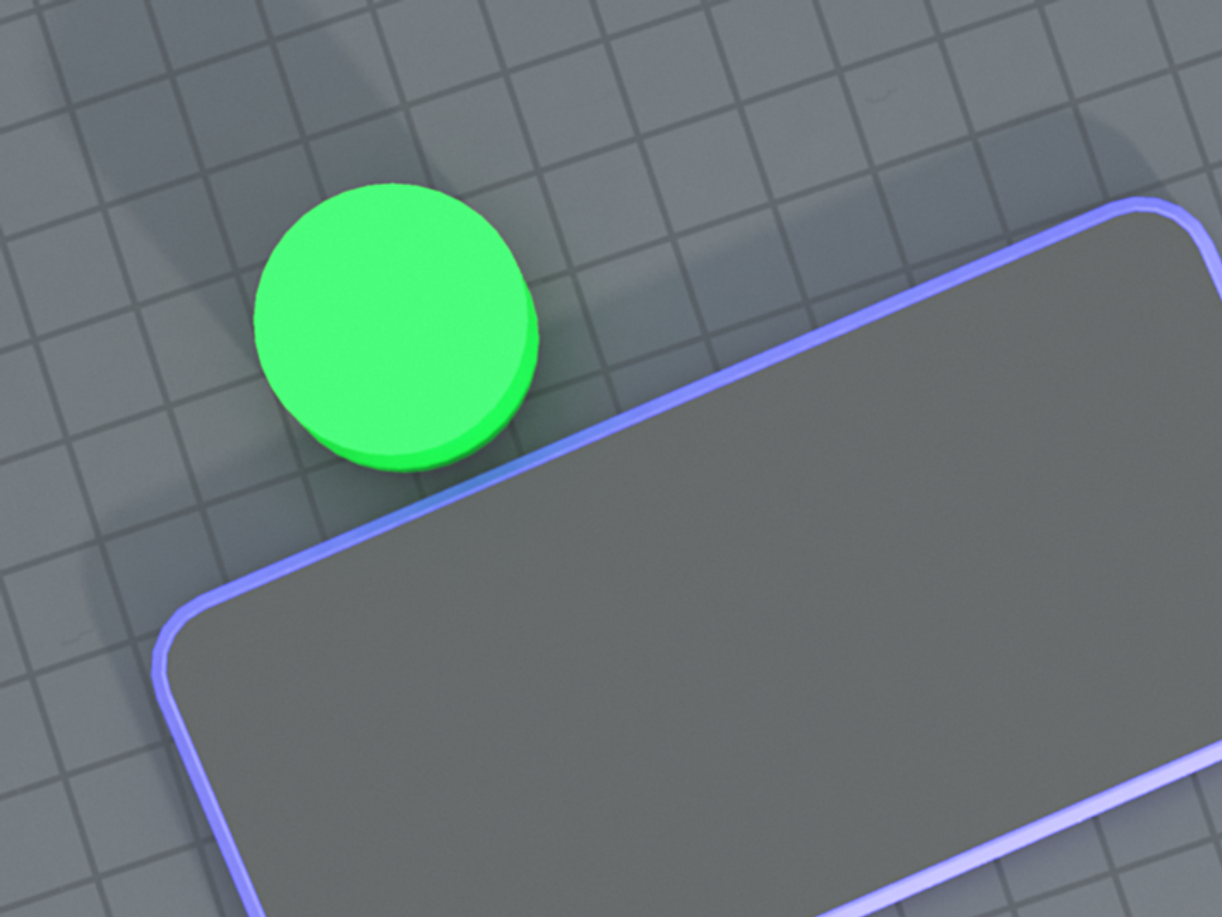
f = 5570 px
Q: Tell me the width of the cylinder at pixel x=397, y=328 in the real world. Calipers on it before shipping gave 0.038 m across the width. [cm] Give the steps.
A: Real size = 3.8 cm, as given
So the width is 3.8 cm.
